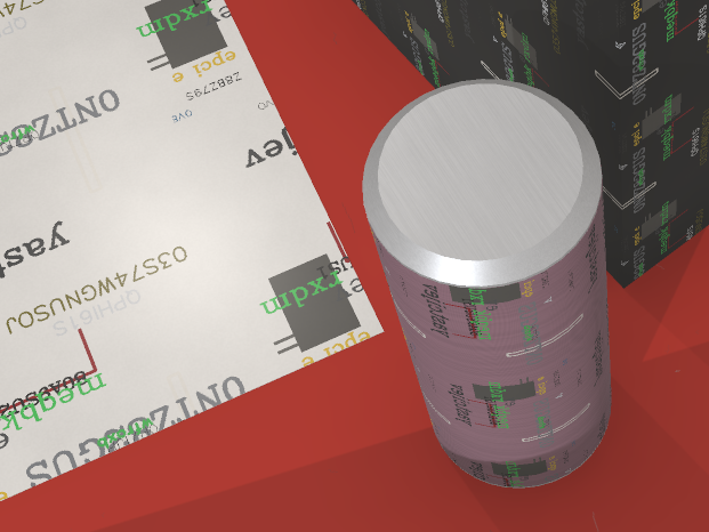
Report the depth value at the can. approximately 34 centimeters
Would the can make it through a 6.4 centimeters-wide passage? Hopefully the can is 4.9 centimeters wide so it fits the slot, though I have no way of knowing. yep
